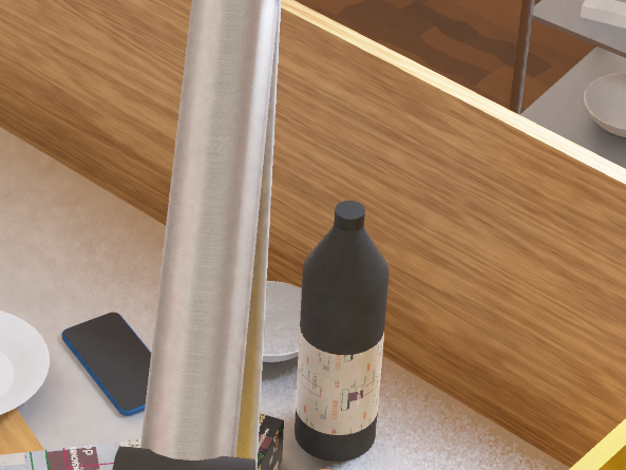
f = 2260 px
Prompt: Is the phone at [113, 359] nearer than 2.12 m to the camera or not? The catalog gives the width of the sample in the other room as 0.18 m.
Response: no

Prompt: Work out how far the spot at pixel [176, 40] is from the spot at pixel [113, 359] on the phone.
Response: 0.38 m

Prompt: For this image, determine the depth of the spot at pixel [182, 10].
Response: 2.58 m

